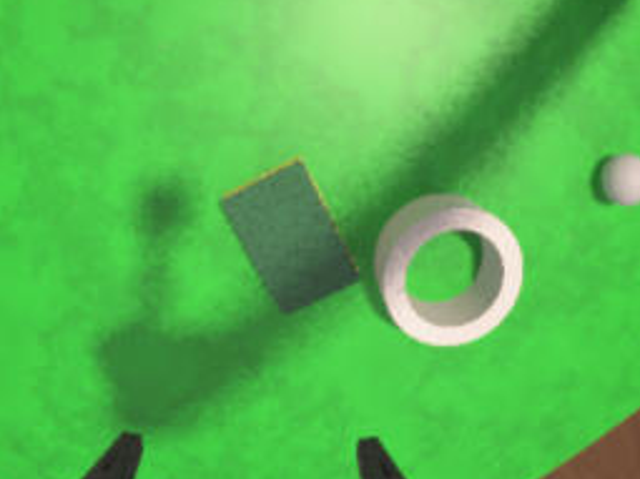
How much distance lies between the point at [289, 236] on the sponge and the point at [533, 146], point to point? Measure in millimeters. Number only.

206

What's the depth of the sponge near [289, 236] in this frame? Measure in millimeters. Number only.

375

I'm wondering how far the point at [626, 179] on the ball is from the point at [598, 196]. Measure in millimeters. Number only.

45

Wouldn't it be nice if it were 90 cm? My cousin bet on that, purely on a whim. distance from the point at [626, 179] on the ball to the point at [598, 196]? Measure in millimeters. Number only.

45

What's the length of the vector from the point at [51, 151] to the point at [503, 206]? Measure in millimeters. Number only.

364

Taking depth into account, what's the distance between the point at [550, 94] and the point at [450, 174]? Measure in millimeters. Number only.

107

